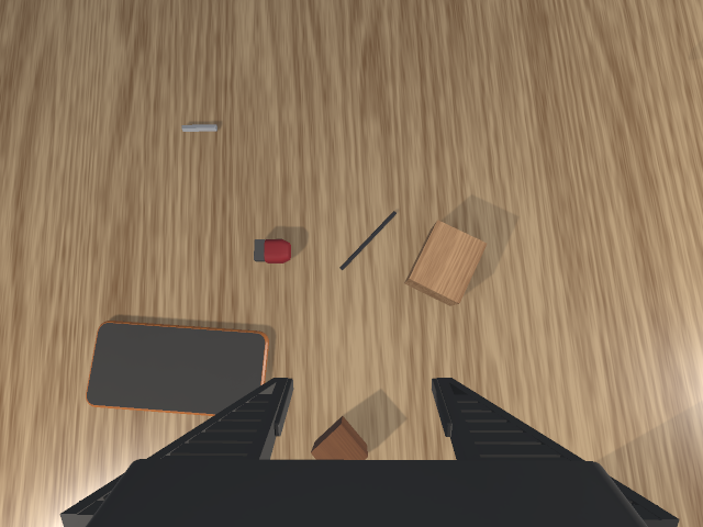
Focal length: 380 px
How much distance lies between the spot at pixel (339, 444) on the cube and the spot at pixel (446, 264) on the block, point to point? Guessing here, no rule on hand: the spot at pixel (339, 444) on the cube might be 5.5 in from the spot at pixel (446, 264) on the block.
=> Roughly 6.5 in in a straight line.
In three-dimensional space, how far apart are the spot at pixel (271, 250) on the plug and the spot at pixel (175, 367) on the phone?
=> ~5.1 in
